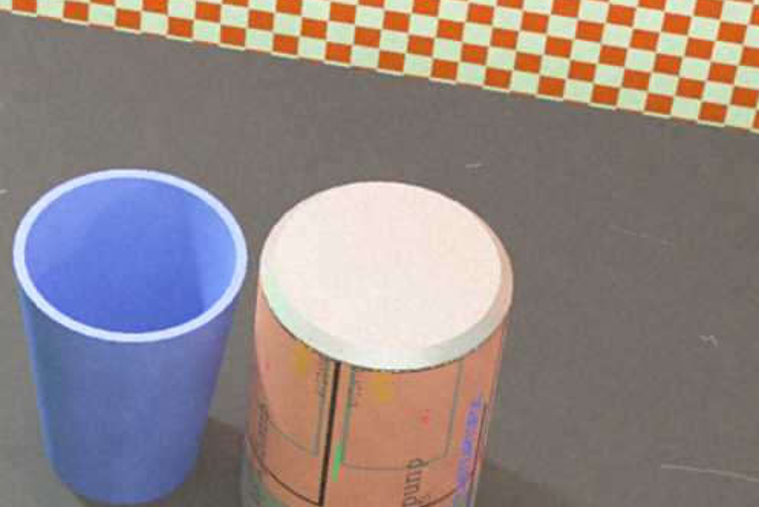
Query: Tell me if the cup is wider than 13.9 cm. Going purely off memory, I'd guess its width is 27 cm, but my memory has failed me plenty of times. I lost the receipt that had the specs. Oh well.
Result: No
